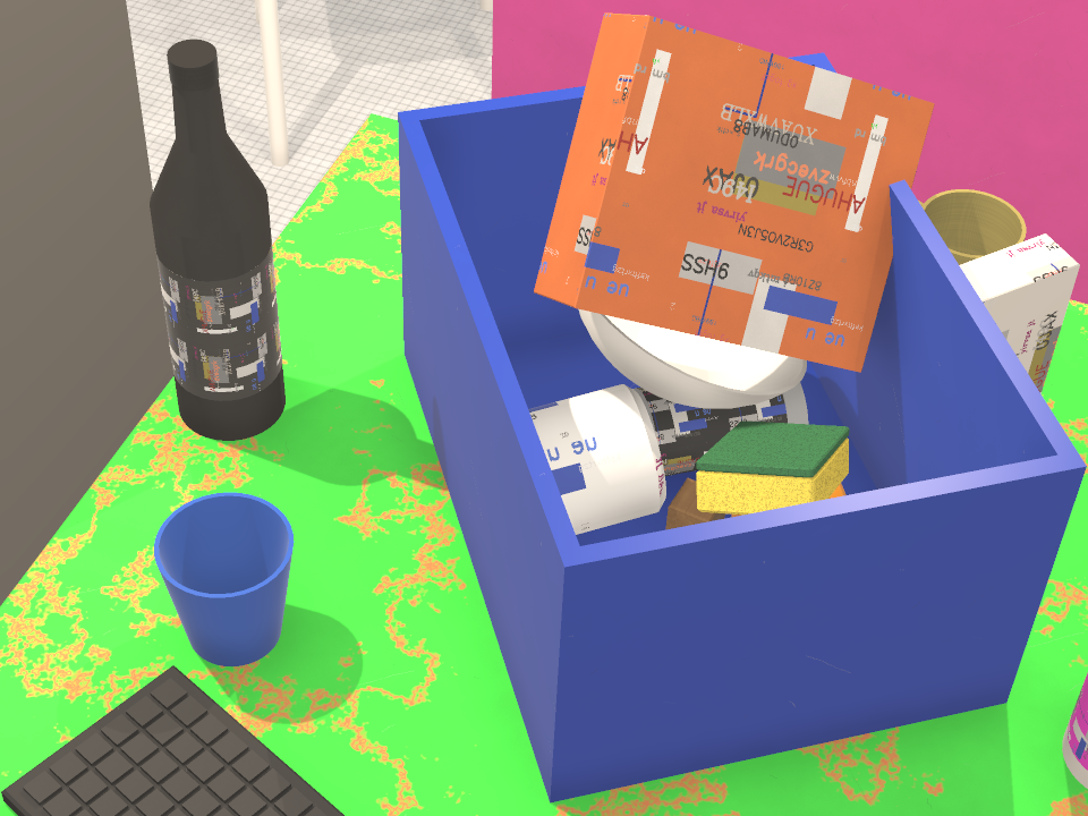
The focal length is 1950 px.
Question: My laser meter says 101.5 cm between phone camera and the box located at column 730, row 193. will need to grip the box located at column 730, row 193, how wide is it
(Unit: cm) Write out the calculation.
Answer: Distance = 101.5 cm (your figure)
Edge pixels: (569, 150), (891, 233)
Size in the image = √((891 − 569)² + (233 − 150)²) = 333 px
Real size = distance × size in the image ÷ focal length = 101.5 × 333 ÷ 1950 = 17.3 cm
